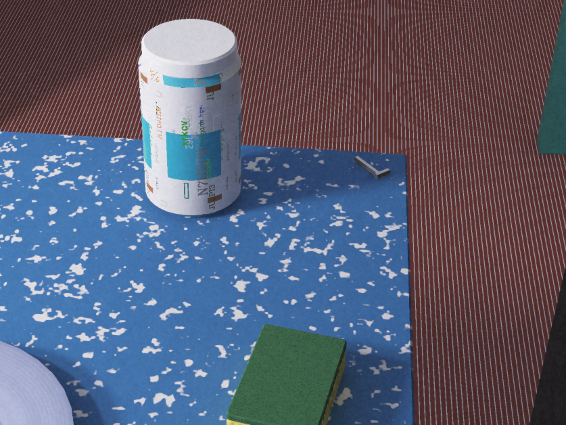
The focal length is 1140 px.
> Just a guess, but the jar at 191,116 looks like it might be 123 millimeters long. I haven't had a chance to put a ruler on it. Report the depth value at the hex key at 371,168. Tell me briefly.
Depth: 1033 millimeters.
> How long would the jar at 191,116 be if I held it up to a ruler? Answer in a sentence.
It's about 165 millimeters long.
